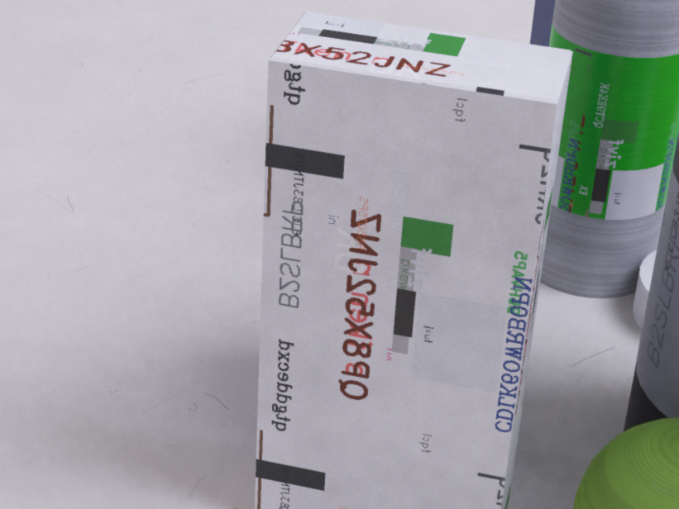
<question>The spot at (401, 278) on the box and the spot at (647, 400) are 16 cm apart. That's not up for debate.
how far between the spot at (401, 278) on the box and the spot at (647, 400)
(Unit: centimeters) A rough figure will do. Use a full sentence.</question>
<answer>Going straight from the spot at (401, 278) on the box to the spot at (647, 400) covers 16 cm.</answer>
